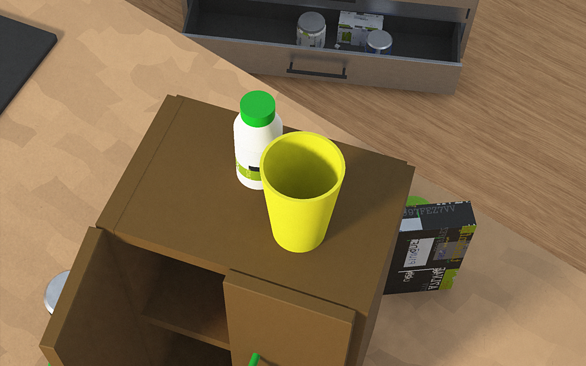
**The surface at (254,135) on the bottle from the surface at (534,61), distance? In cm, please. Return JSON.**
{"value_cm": 192.5}

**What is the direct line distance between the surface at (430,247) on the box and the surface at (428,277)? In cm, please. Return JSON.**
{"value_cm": 8.6}

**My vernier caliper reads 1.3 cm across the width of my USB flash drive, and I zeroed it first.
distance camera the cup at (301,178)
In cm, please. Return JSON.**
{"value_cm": 72.6}

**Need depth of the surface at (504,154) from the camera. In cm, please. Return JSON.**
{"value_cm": 226.5}

